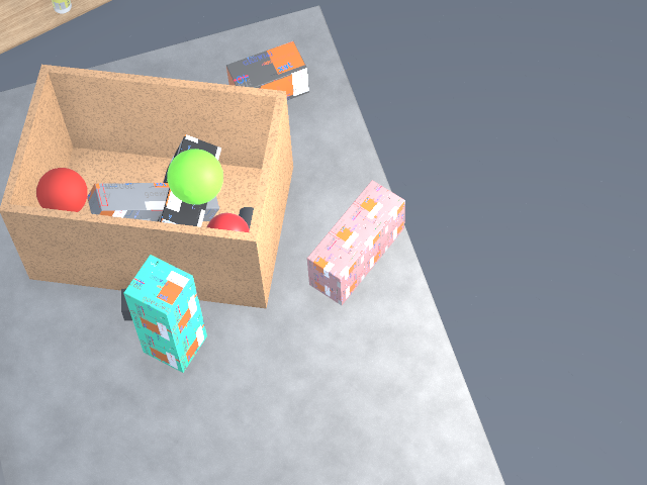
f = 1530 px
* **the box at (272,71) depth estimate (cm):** 250
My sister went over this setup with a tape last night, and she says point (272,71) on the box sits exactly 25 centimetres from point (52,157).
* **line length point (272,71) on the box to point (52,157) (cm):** 25
